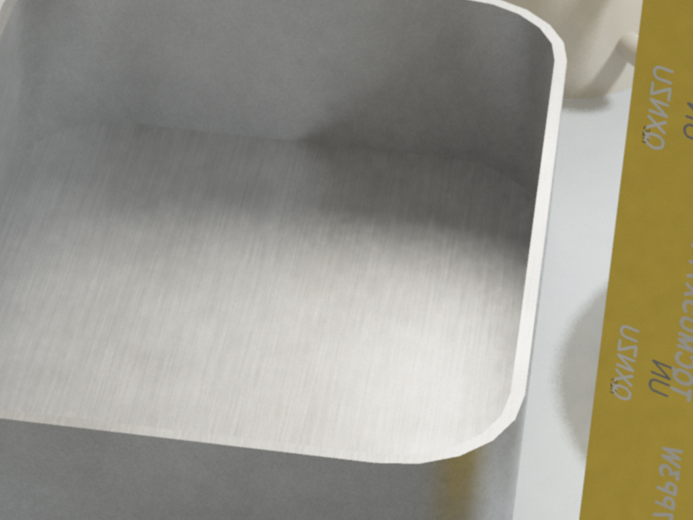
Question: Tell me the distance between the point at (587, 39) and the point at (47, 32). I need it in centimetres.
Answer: 20.5 cm

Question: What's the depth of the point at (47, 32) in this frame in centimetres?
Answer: 105.8 cm

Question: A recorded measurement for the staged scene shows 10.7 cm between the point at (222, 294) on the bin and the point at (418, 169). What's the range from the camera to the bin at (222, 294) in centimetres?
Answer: 100.9 cm

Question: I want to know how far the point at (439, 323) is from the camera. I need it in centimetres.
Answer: 100.2 cm

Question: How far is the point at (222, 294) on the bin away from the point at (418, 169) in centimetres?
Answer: 10.7 cm

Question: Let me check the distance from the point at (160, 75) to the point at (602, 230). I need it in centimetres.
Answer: 17 cm

